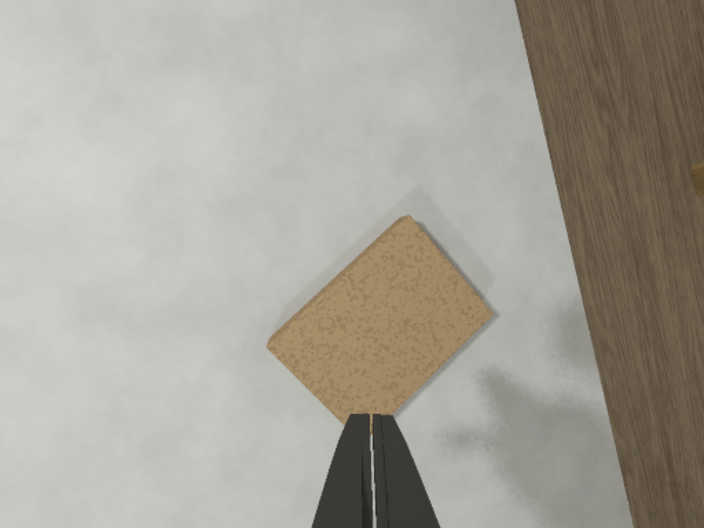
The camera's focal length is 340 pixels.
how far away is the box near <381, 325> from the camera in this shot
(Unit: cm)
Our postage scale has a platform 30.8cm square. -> about 23.4cm
